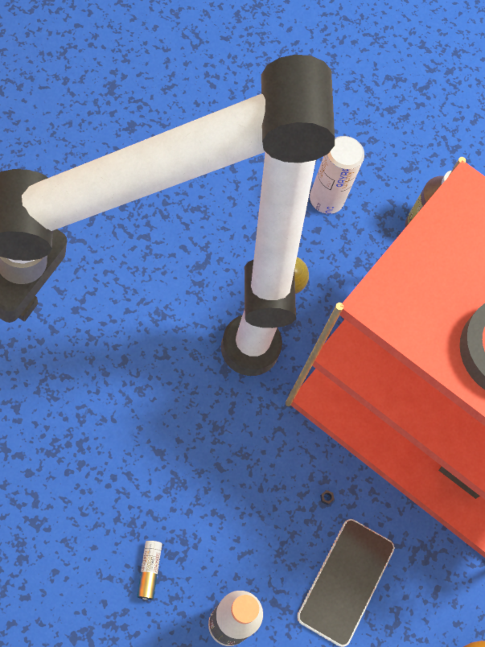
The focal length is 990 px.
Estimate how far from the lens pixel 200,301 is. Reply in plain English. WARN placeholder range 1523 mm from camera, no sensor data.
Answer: Pixel 200,301 is at a depth of 1396 mm.
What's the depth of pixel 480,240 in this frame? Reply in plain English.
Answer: The distance from the camera to pixel 480,240 is 1103 mm.
